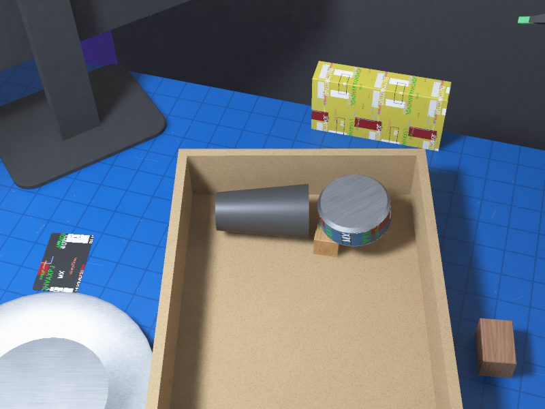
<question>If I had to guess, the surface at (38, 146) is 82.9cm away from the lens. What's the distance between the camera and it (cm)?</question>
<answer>109.9</answer>
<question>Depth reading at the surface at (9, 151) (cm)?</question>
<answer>109.4</answer>
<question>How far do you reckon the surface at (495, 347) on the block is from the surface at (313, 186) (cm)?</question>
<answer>30.4</answer>
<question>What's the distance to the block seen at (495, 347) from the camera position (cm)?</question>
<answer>86</answer>
